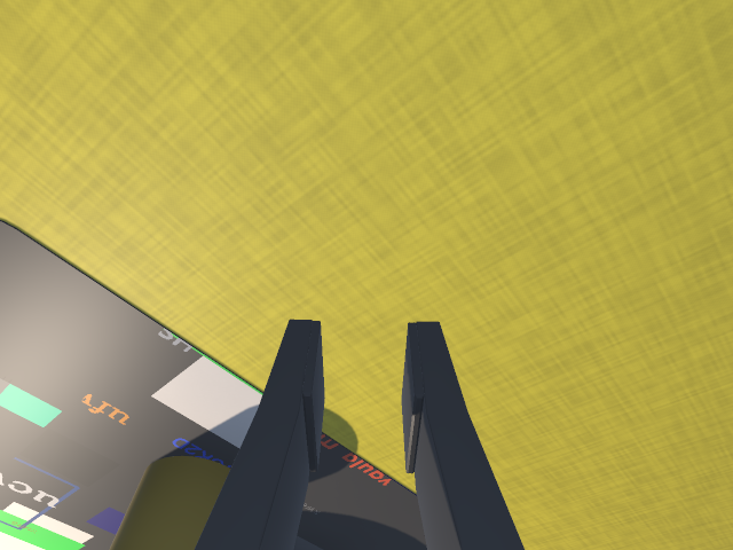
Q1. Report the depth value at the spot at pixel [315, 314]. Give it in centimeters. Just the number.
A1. 15.9

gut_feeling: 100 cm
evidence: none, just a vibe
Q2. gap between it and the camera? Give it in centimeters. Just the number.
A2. 15.9

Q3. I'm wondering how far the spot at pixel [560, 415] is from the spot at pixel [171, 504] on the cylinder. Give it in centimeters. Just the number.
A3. 15.5

